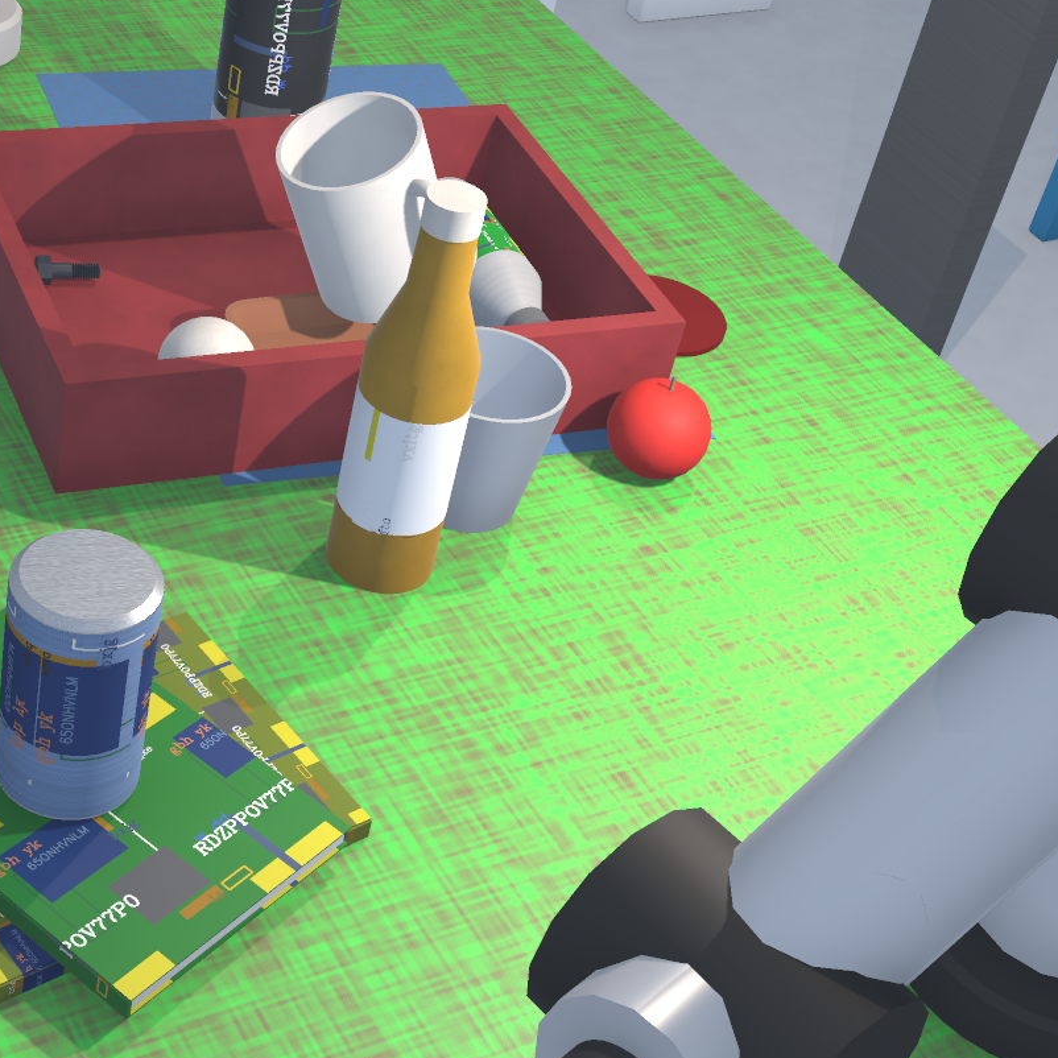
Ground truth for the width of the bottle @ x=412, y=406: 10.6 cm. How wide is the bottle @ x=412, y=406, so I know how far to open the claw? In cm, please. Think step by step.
Actual size ≈ 10.6 cm (from the question)
Answer: 10.6 cm
